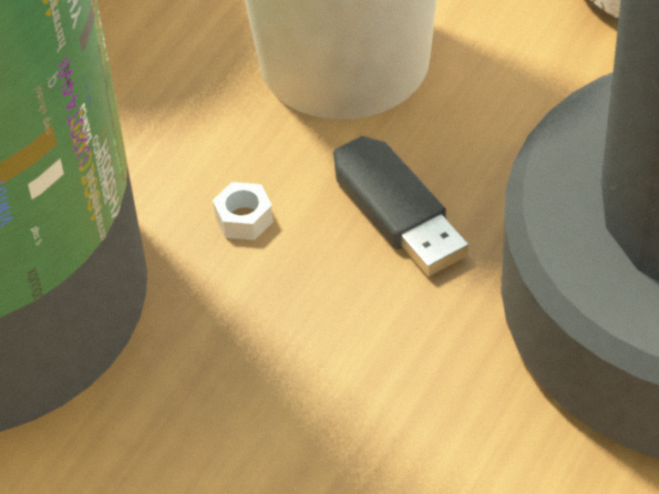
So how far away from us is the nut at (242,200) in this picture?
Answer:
The camera is separated from the nut at (242,200) by 0.467 metres.
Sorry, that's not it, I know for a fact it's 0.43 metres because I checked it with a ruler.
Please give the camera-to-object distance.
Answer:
The nut at (242,200) is at a depth of 0.43 metres.
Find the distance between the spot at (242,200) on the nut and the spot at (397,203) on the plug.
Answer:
The 3D distance between the spot at (242,200) on the nut and the spot at (397,203) on the plug comes to 0.037 metres.
